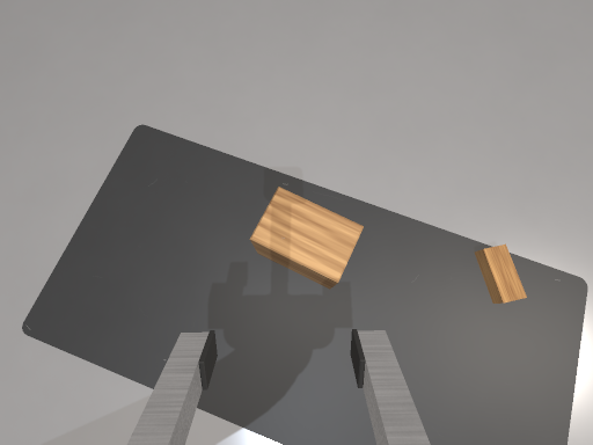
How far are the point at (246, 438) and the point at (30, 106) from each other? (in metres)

about 0.43 metres

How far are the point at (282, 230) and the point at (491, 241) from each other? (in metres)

about 0.23 metres

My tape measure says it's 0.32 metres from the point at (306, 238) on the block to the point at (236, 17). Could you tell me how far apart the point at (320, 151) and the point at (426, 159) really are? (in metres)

about 0.12 metres

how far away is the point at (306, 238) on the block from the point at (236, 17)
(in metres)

0.32 metres

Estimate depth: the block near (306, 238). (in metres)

about 0.27 metres

